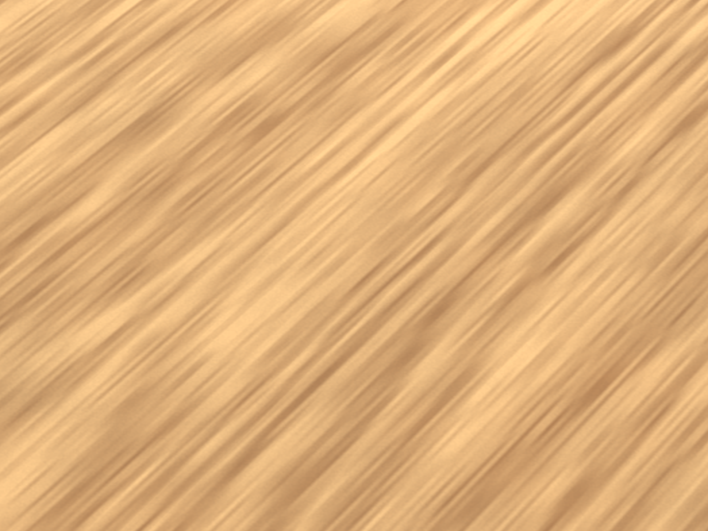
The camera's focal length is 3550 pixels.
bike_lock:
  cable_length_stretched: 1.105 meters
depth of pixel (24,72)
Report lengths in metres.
0.875

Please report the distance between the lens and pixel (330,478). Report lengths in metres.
0.767

